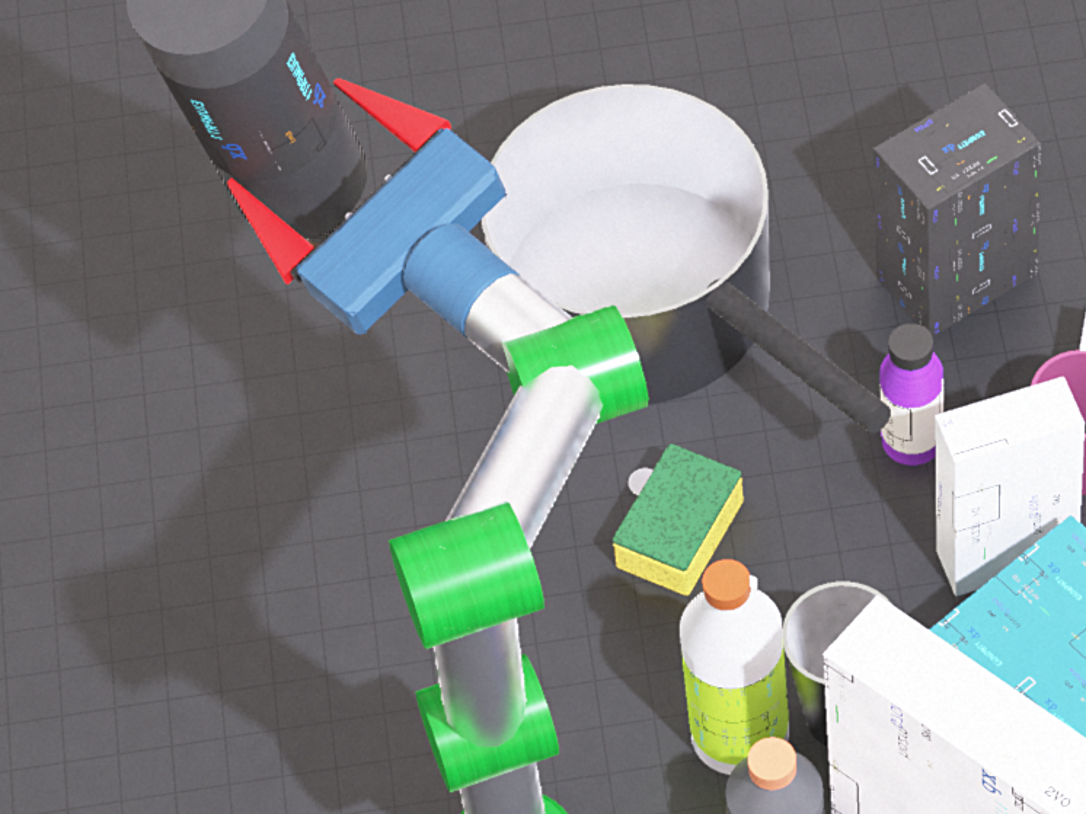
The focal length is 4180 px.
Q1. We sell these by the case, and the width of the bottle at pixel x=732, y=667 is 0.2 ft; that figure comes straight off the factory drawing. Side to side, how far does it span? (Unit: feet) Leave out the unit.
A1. 0.2

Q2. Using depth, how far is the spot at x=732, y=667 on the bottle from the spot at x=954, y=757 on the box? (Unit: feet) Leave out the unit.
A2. 0.7

